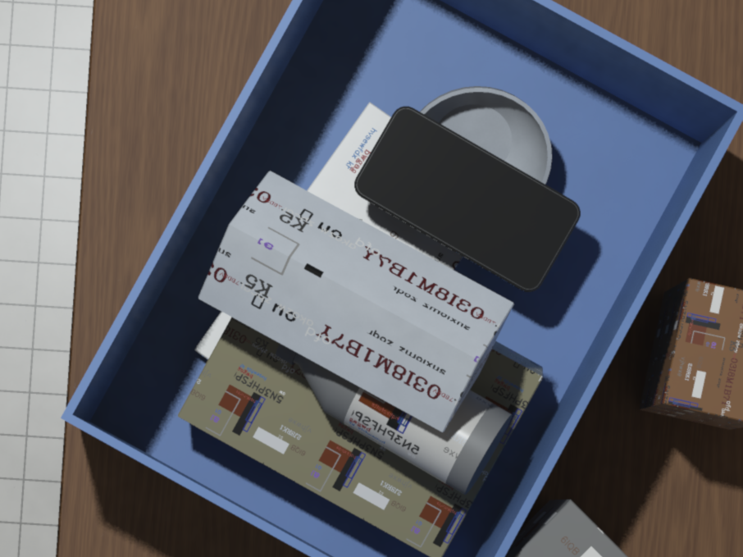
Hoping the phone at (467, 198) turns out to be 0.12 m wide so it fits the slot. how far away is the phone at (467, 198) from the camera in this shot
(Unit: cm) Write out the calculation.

Actual size ~ 7.2 cm
Endpoints: (441, 243), (493, 154)
Size in pixels = sqrt((493 - 441)**2 + (243 - 154)**2) = 103 px
Focal length ~ 3740 px
Distance = focal length * actual size / size in pixels = 3740 * 7.2 / 103 = 261.4 cm
